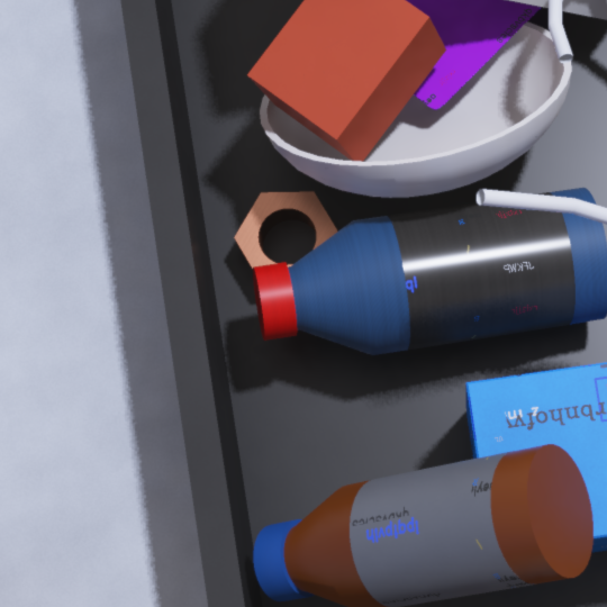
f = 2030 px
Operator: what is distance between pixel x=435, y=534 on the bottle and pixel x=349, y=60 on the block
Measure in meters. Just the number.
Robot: 0.192
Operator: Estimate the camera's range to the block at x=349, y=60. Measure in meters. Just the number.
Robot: 0.793
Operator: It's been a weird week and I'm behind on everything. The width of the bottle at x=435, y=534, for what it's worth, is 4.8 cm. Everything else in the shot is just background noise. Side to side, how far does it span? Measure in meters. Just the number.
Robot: 0.048
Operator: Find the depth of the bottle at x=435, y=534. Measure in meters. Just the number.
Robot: 0.729
